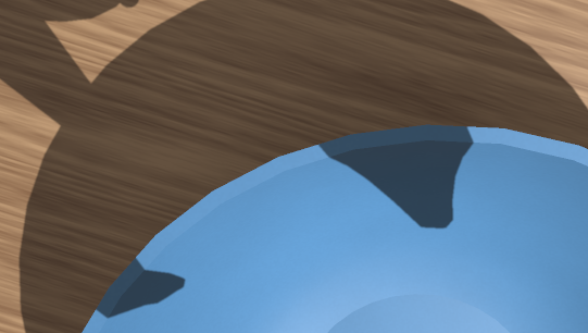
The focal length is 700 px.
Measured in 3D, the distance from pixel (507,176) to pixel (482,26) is 5 centimetres.
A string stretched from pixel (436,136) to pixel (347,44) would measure 6 centimetres.
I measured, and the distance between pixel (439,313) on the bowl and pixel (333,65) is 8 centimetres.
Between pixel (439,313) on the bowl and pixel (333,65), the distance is 8 centimetres.
